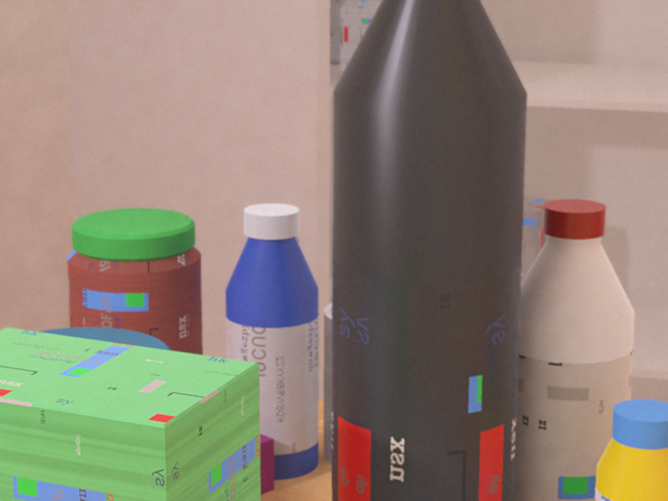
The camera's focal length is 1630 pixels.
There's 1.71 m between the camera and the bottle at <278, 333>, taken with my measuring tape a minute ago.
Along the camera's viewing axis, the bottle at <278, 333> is 1.71 m out.
